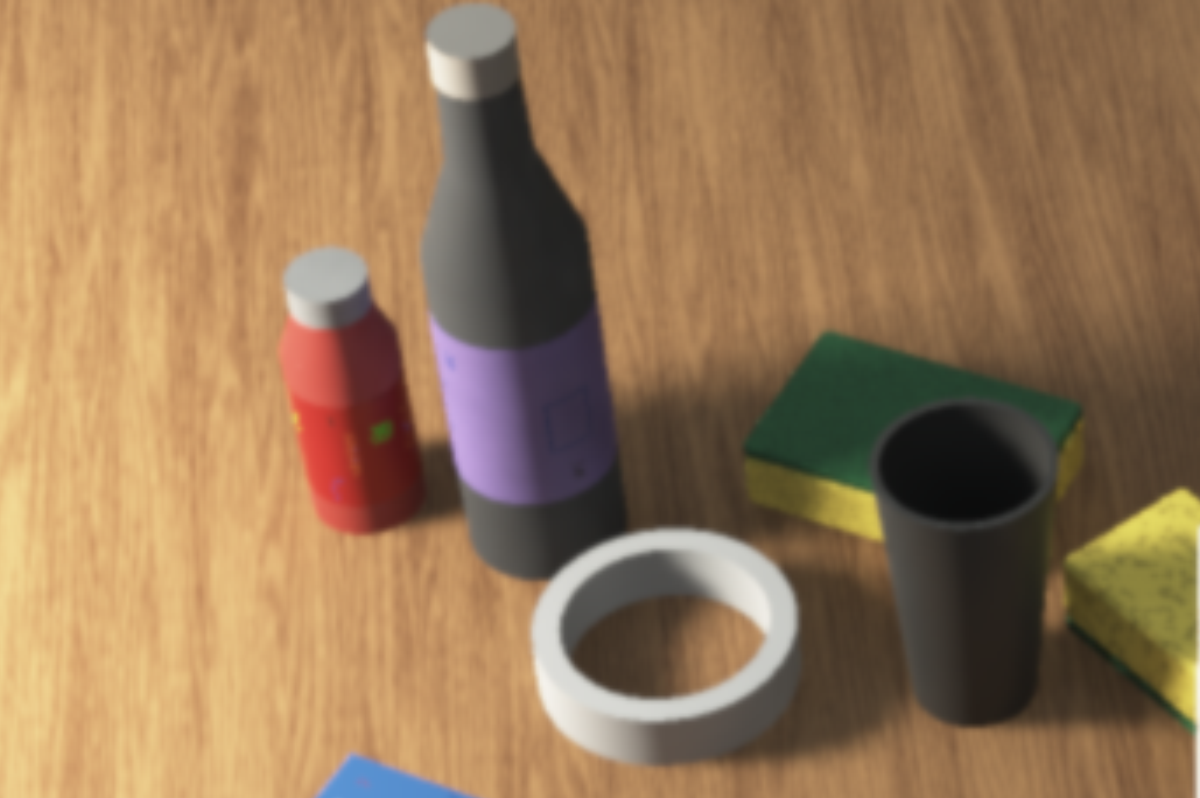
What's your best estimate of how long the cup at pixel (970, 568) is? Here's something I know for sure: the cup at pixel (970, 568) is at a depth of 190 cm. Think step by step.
Depth = 190.0 cm (given)
Edges: (963, 400), (963, 726)
Size in pixels = 726 - 400 = 326 px
Focal length ~ 4100 px
Actual size = depth * size in pixels / focal length = 190.0 * 326 / 4100 = 15.1 cm
